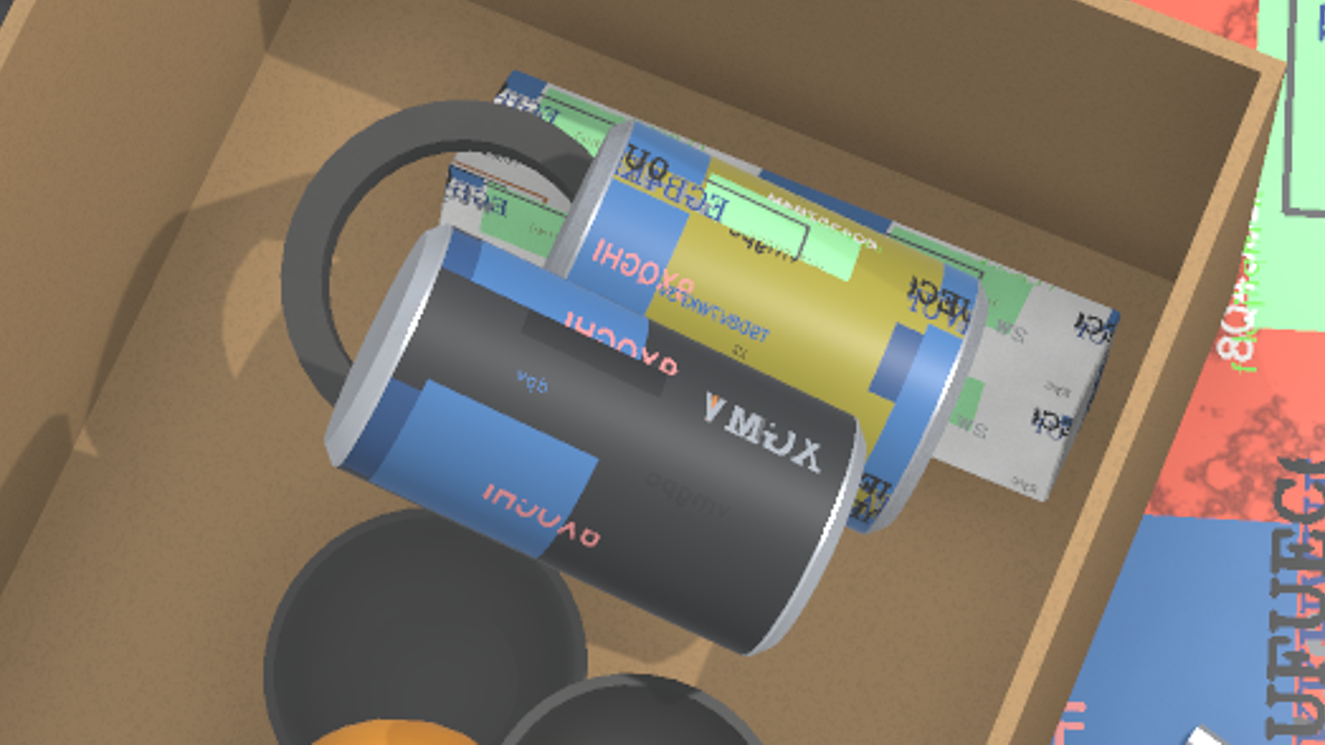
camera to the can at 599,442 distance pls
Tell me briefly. The camera sees the can at 599,442 at a depth of 1078 mm.
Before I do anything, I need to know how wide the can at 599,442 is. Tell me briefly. For the can at 599,442, the width is 65 mm.
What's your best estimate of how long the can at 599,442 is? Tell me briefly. The overall length of the can at 599,442 works out to 126 mm.
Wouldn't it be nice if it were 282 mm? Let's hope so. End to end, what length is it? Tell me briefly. The longest visible dimension of the can at 599,442 is 126 mm.
